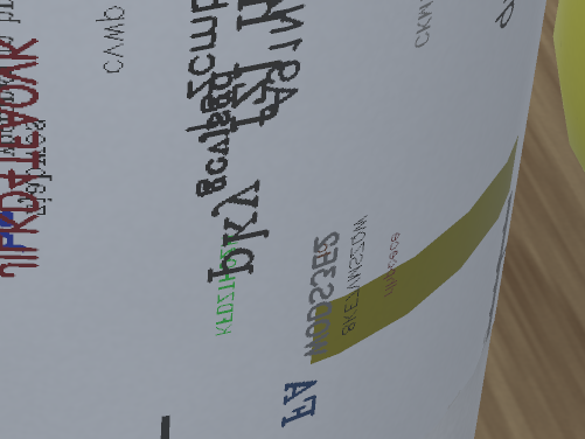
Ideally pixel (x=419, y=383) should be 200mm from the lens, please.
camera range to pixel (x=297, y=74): 175mm
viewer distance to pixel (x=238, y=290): 187mm
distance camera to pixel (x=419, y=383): 211mm
